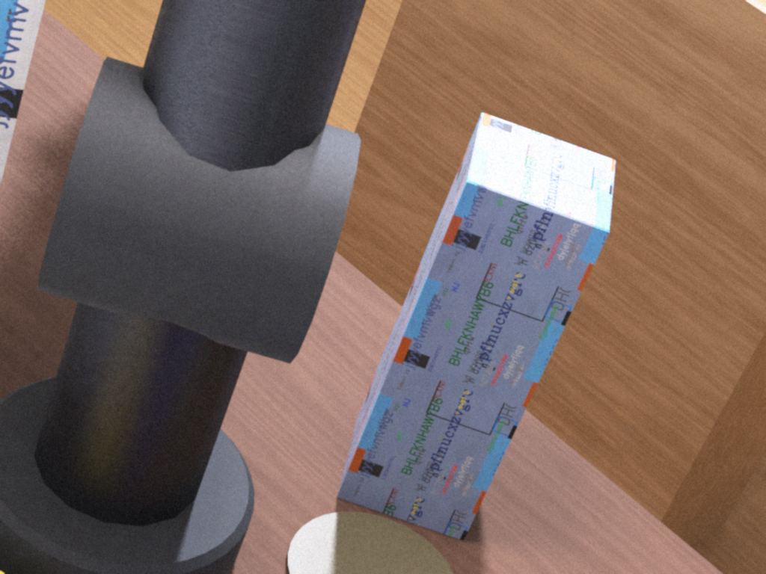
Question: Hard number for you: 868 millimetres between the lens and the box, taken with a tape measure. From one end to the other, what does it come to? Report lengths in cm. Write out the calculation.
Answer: Distance = 86.8 cm (as stated)
Opposite edges: (403, 520), (558, 140)
Size in pixels = √((558 − 403)² + (520 − 140)²) = 410 px
Focal length ≈ 1970 px
Actual size = distance × size in pixels / focal length = 86.8 × 410 / 1970 = 18.1 cm
